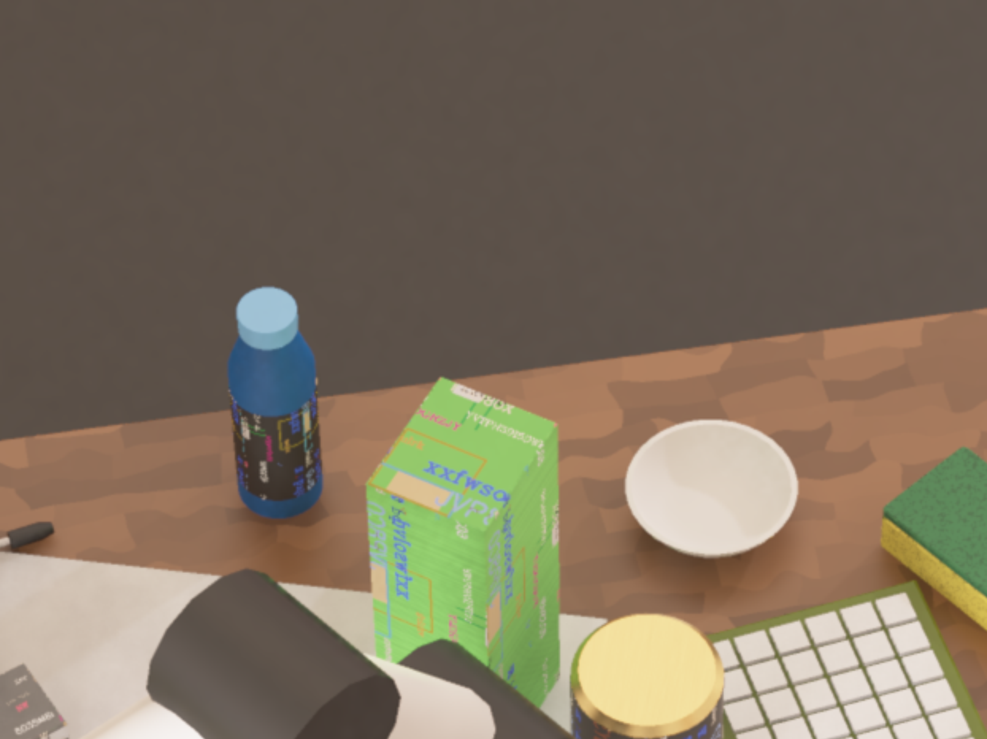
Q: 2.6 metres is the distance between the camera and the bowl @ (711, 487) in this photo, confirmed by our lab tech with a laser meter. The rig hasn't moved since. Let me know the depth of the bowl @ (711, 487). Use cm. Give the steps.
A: Depth ~ 260.0 cm (given)
There's nothing to calculate: the depth is 260.0 cm.
